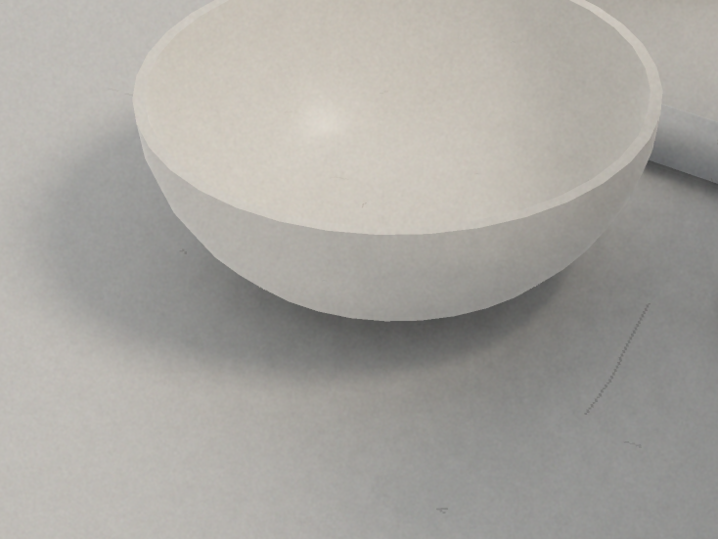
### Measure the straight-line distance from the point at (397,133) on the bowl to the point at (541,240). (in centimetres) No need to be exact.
11

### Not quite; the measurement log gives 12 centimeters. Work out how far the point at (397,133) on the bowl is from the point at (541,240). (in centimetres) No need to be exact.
12

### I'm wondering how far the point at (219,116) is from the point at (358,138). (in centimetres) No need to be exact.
5

